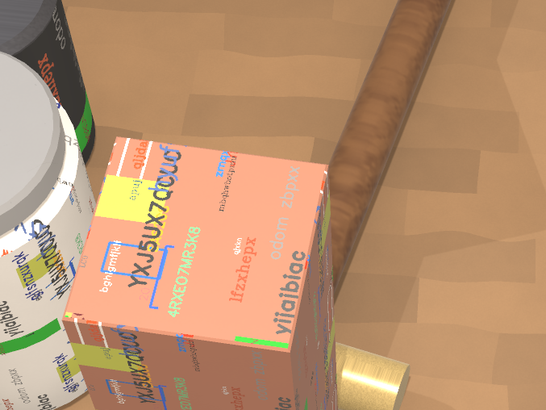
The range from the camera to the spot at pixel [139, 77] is 733 mm.
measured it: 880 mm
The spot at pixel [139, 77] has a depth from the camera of 880 mm.
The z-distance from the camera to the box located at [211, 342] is 516 mm.
